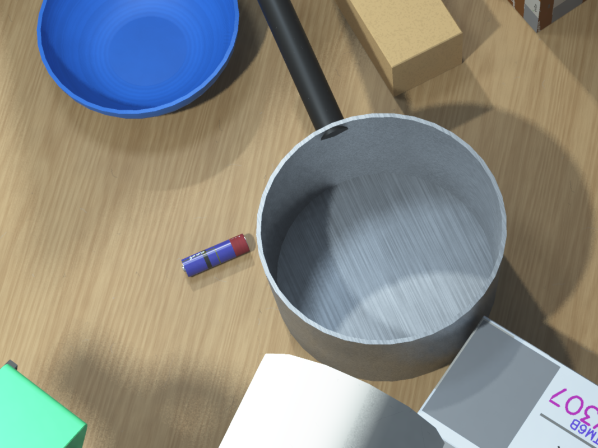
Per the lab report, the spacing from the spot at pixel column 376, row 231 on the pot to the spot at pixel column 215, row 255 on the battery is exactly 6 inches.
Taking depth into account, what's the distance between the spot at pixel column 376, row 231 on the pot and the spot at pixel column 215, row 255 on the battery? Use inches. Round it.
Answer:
6 inches.
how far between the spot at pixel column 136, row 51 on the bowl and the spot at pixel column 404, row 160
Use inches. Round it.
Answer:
12 inches.
